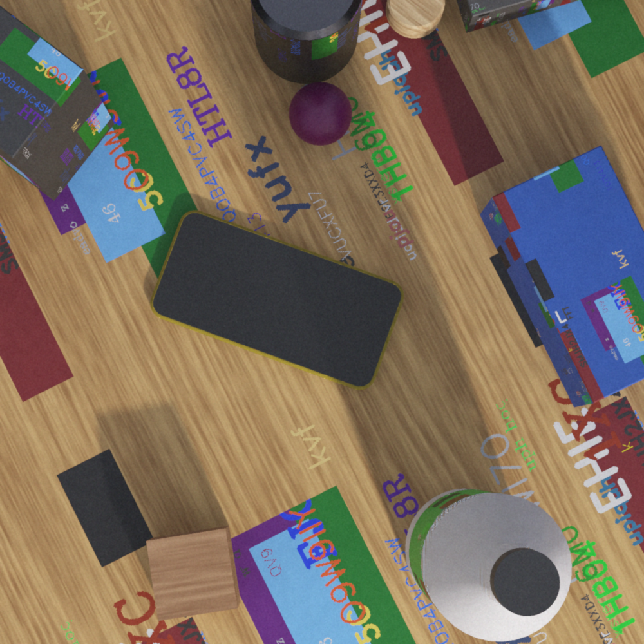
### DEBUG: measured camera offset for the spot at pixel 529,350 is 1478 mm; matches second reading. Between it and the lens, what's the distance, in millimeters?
Seen from the camera, the spot at pixel 529,350 lies at a depth of 1478 mm.

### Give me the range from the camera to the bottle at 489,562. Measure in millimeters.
Seen from the camera, the bottle at 489,562 lies at a depth of 1104 mm.

